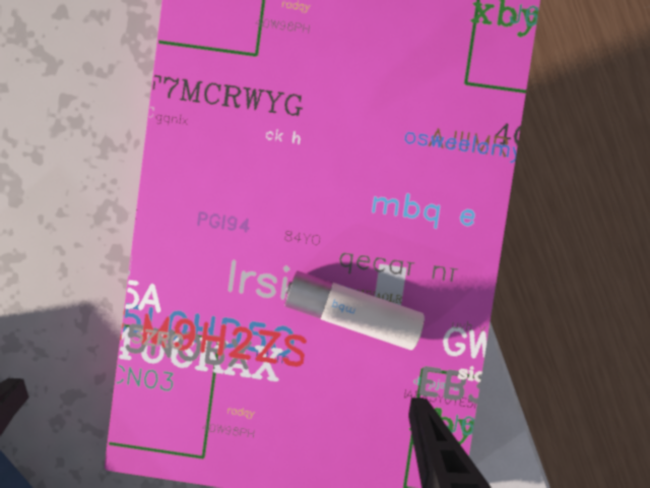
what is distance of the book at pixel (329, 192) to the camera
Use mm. Approximately 180 millimetres.
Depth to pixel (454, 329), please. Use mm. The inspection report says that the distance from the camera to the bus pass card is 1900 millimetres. Approximately 181 millimetres.
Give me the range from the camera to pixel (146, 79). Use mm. Approximately 198 millimetres.
